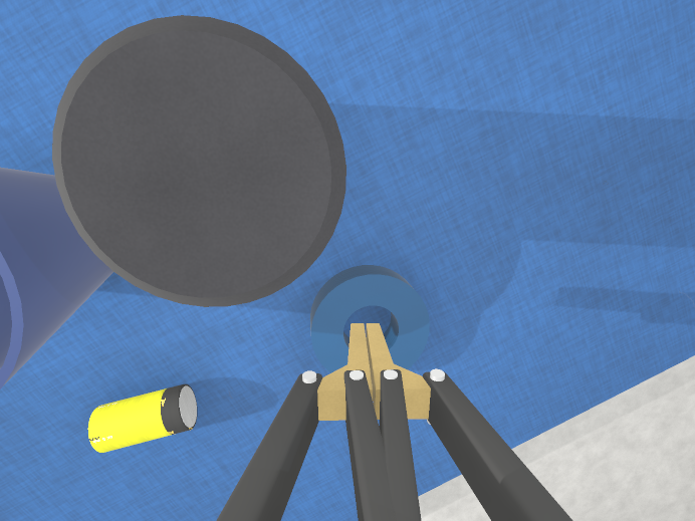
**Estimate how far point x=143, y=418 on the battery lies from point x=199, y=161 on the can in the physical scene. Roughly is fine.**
Around 18 cm.

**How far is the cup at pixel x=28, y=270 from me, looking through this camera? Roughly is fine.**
Around 11 cm.

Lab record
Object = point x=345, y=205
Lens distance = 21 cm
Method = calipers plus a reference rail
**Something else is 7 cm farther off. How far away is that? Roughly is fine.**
28 cm.

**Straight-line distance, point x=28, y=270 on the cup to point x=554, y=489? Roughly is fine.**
Around 152 cm.

